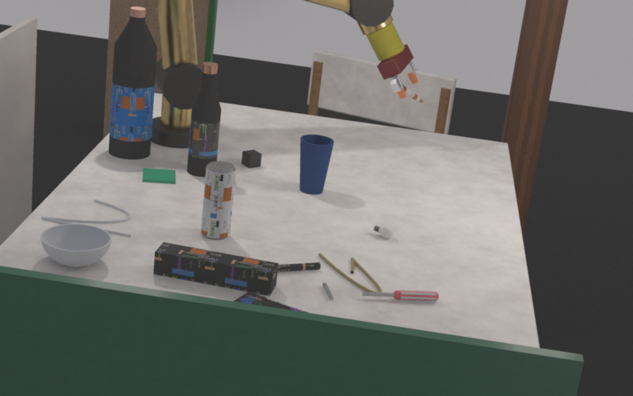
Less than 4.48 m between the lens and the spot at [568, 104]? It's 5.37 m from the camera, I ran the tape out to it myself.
no
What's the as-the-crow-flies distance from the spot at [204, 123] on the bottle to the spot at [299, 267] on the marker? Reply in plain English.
0.4 m
